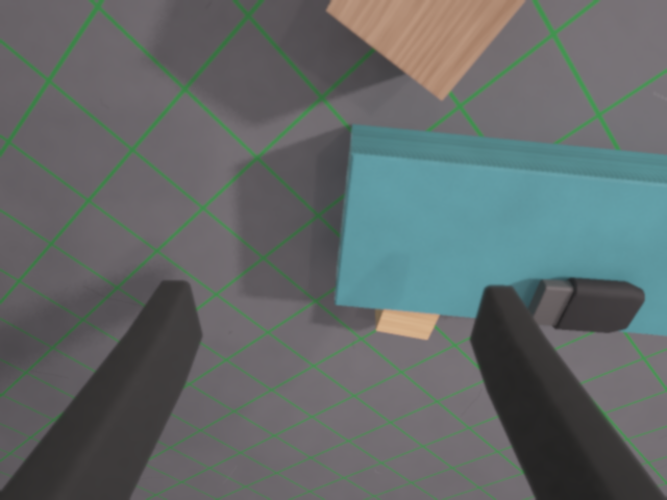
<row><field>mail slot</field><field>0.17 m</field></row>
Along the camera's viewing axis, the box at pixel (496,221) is 0.154 m out.
